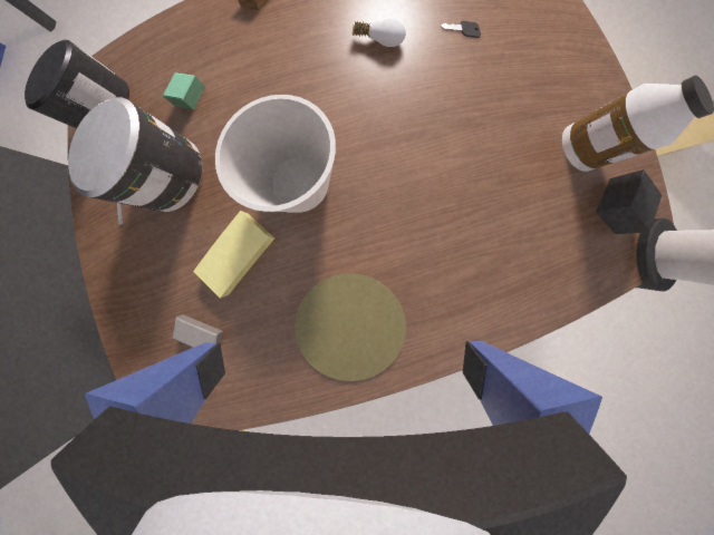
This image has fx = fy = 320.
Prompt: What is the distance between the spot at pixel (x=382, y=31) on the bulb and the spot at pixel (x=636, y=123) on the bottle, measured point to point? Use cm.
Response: 23.4

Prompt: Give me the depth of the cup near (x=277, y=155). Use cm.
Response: 24.6

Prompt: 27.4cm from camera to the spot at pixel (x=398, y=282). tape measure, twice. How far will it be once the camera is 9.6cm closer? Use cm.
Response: 17.8

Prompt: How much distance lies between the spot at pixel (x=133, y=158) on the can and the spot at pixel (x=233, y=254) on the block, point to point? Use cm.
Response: 11.5

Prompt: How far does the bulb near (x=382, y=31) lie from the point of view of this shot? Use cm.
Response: 23.8

